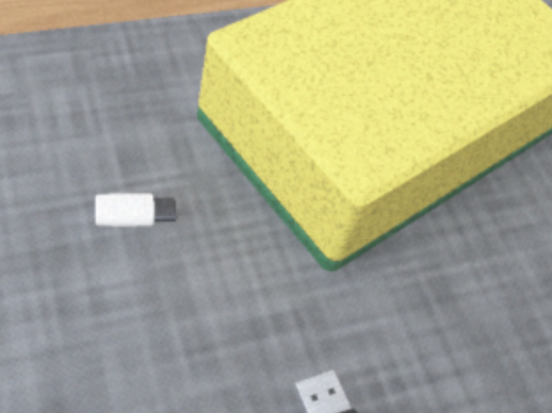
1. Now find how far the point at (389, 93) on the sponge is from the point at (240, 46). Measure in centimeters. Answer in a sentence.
The distance from the point at (389, 93) on the sponge to the point at (240, 46) is 4.7 cm.
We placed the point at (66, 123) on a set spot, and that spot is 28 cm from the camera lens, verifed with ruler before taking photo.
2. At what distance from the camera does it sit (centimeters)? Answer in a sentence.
The range from the camera to the point at (66, 123) is 28 cm.
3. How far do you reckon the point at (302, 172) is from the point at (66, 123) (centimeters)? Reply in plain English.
Straight-line distance, the point at (302, 172) to the point at (66, 123): 8.6 cm.
